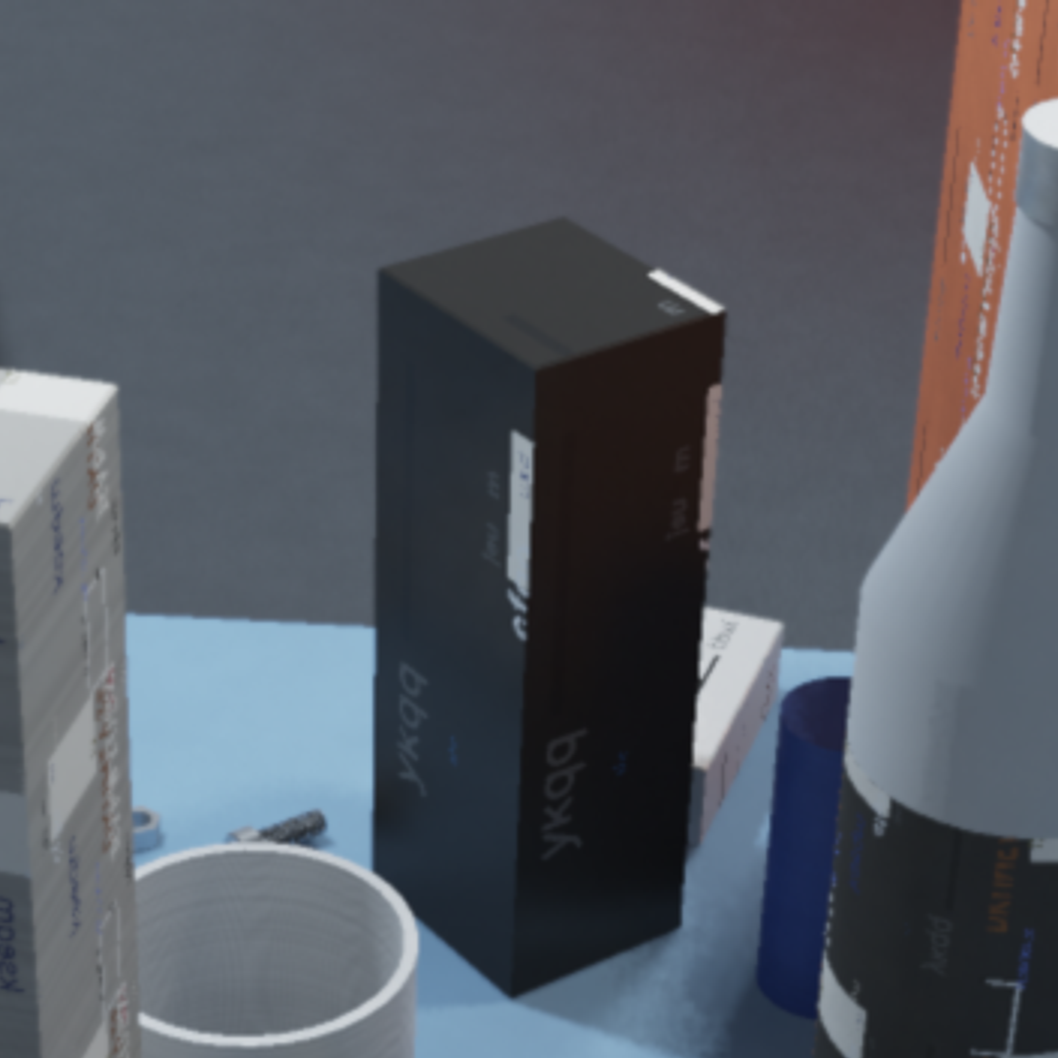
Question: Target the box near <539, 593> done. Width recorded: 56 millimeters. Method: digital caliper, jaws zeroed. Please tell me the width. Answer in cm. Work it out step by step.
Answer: True span = 5.6 cm, as given
No estimate is needed, so the answer is 5.6 cm.
